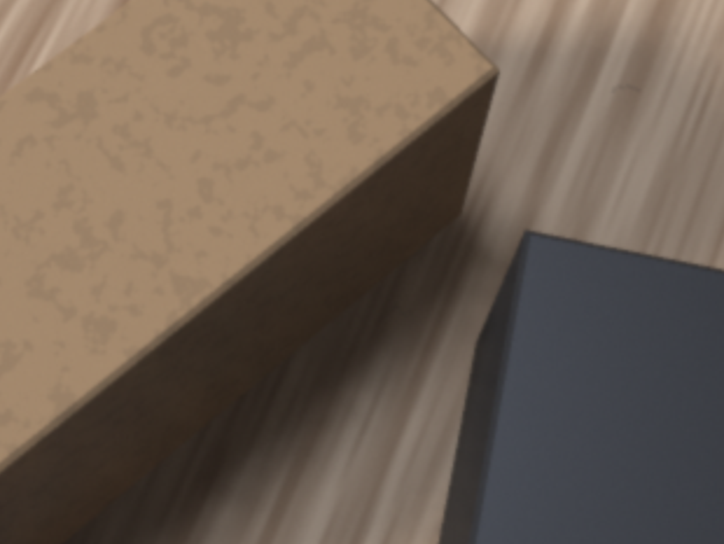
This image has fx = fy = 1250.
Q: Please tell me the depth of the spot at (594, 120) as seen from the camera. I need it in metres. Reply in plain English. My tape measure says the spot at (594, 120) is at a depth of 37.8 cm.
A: Along the camera's viewing axis, the spot at (594, 120) is 0.378 meters out.
